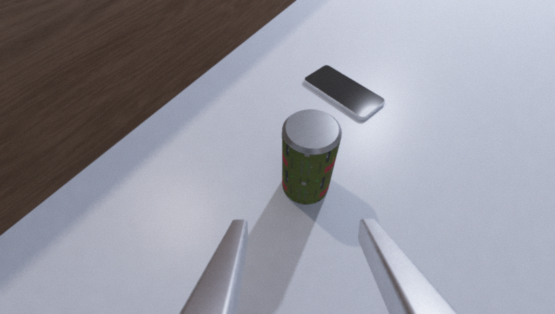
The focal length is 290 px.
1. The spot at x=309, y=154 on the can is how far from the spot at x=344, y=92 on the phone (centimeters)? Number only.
25.9
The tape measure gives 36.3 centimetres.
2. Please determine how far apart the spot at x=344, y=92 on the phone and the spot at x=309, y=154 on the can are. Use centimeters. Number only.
36.3
